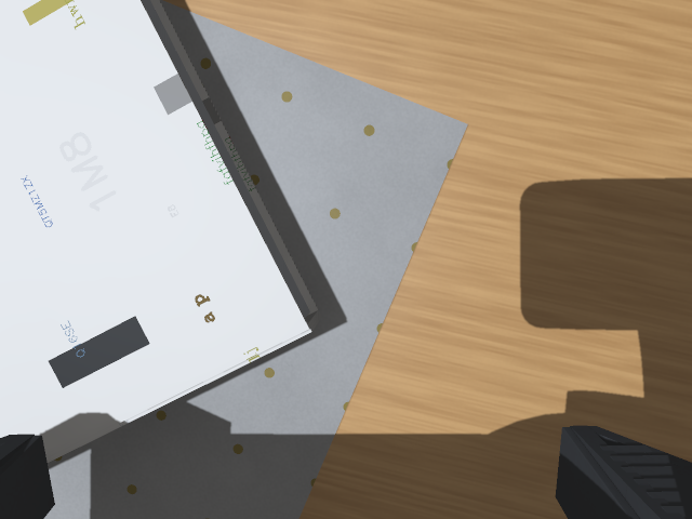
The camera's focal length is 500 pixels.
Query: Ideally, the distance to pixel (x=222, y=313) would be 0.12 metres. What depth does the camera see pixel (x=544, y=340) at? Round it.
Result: 0.13 metres.
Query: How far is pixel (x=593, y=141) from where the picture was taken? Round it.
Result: 0.12 metres.
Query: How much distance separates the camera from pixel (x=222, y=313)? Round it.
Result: 0.11 metres.
